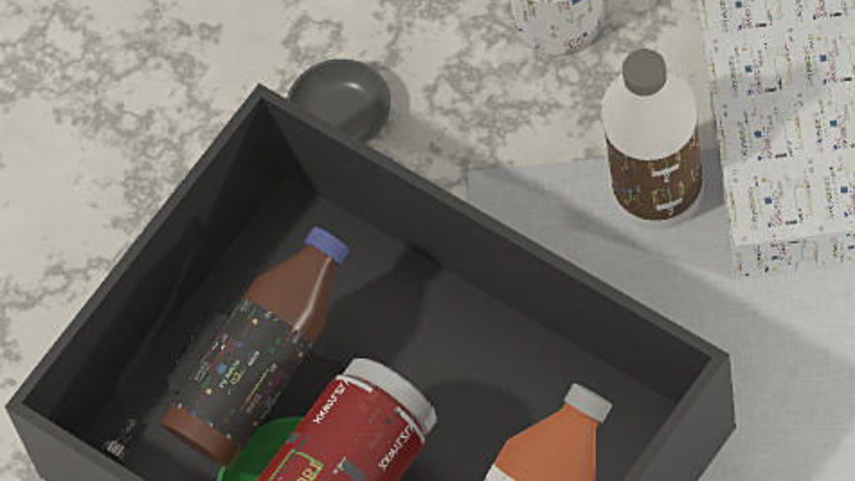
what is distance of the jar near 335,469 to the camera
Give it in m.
Looks like 2.62 m.
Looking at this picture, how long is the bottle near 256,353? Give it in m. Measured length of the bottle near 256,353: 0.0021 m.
0.0021 m can't be right. It looks like about 0.18 m.
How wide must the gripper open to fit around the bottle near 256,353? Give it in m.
0.06 m wide.
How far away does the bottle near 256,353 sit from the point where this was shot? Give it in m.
That's 2.68 m.
